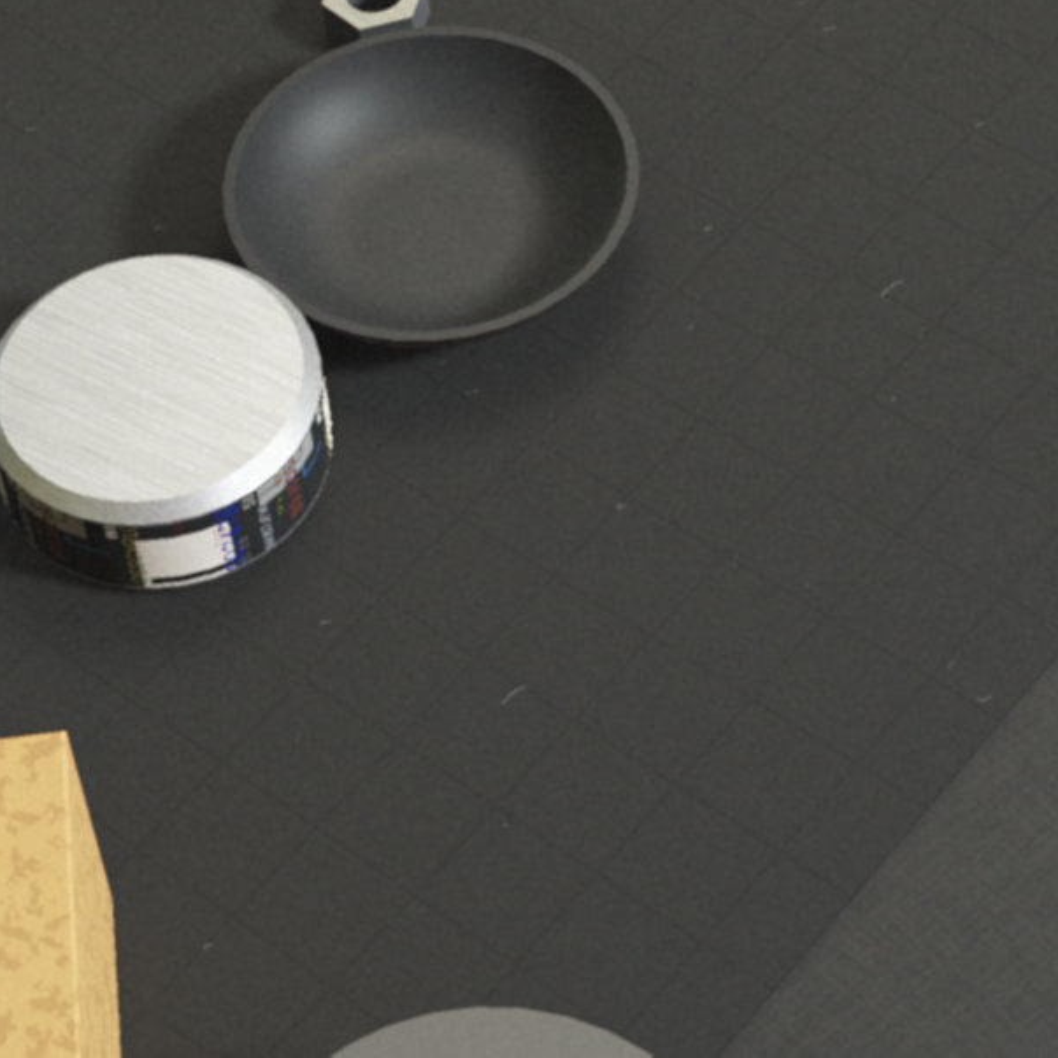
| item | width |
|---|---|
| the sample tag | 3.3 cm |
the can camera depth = 92.1 cm
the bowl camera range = 100.1 cm
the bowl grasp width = 10.8 cm
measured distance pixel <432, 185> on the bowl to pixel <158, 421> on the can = 12.3 cm
